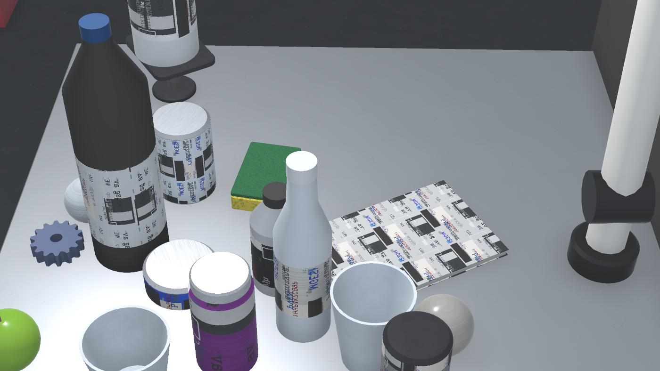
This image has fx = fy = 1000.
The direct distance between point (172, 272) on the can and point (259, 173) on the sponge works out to 7.8 in.
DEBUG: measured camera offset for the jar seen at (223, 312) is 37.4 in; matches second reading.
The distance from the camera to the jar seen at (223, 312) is 37.4 in.
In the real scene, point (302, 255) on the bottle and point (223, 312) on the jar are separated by 3.7 in, point to point.
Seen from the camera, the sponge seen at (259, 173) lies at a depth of 48.3 in.
